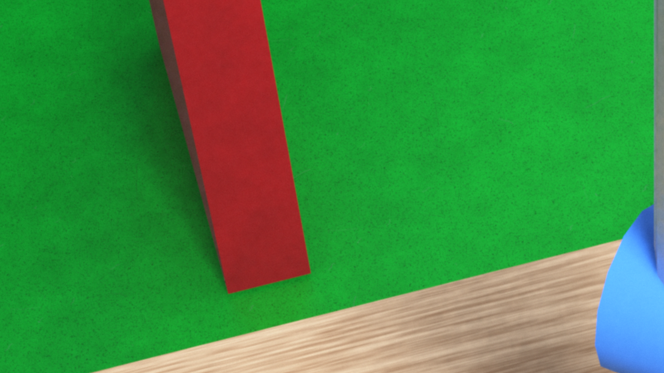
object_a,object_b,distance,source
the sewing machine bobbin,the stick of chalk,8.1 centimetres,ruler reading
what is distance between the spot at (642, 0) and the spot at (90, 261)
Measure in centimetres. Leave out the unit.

73.1

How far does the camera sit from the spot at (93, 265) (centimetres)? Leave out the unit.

242

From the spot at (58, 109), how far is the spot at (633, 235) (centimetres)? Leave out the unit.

194.5

